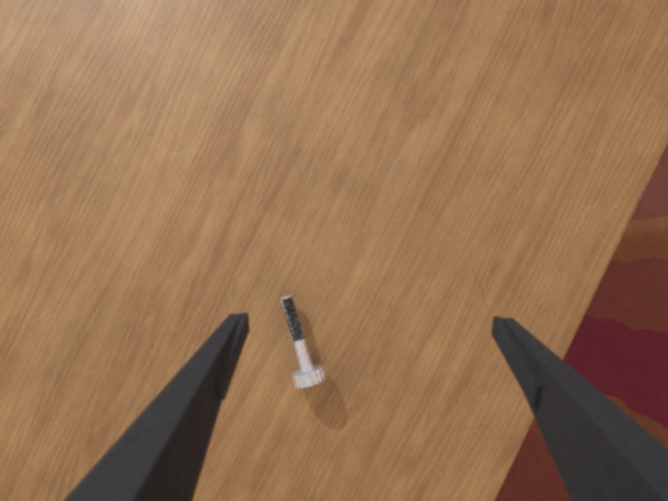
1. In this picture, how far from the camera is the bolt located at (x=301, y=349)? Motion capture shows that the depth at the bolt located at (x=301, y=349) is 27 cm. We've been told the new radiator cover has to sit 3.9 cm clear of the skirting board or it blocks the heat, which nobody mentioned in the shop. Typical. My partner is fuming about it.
27 cm
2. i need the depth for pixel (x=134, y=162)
approximately 28.2 cm
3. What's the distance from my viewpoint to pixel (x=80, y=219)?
approximately 28.1 cm
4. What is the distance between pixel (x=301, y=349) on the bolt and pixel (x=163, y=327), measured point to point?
approximately 8.4 cm
